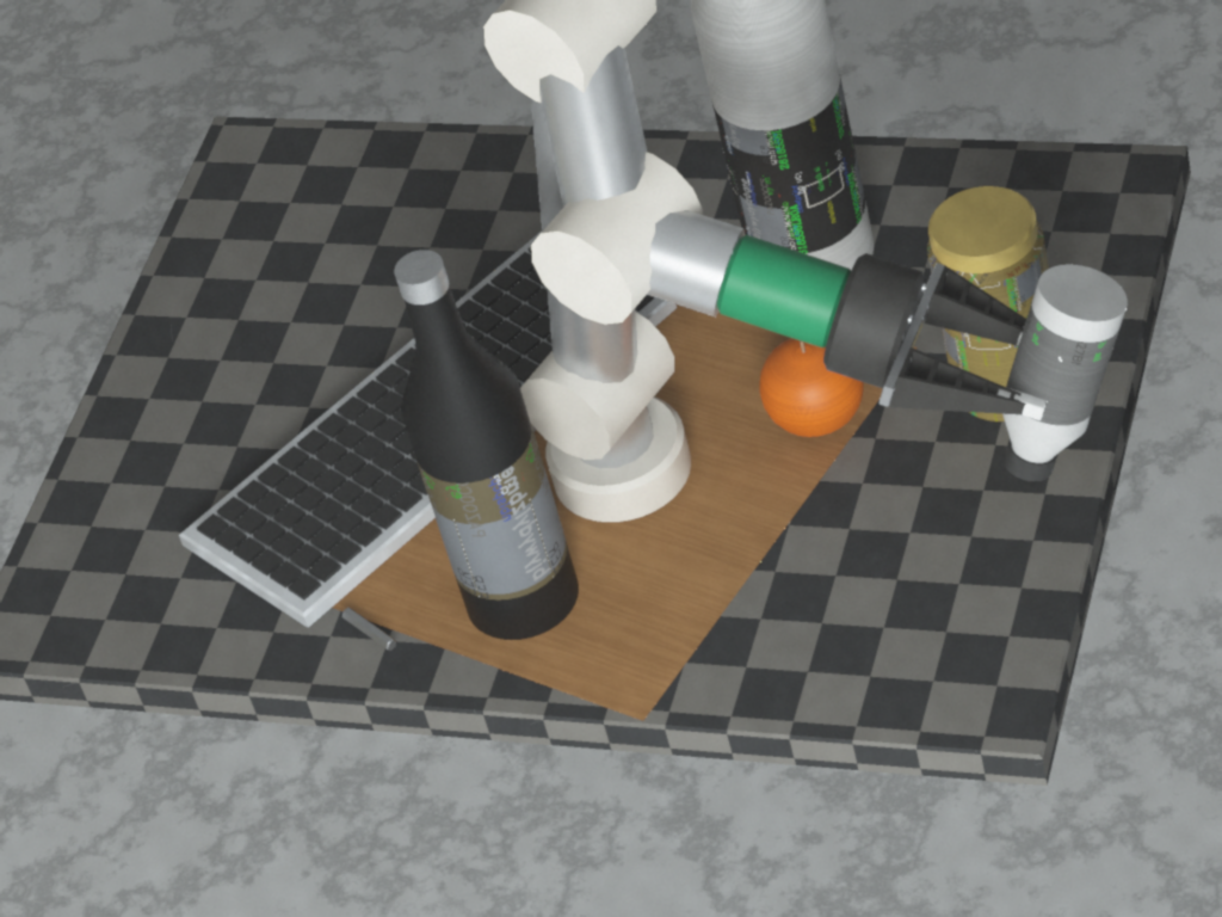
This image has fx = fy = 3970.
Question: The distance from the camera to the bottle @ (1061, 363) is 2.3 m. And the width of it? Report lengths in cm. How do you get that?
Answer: Depth ~ 230.0 cm (your figure)
Endpoints: (1014, 360), (1099, 387)
Size in pixels = sqrt((1099 - 1014)**2 + (387 - 360)**2) = 89 px
True size = depth * size in pixels / focal length = 230.0 * 89 / 3970 = 5.2 cm
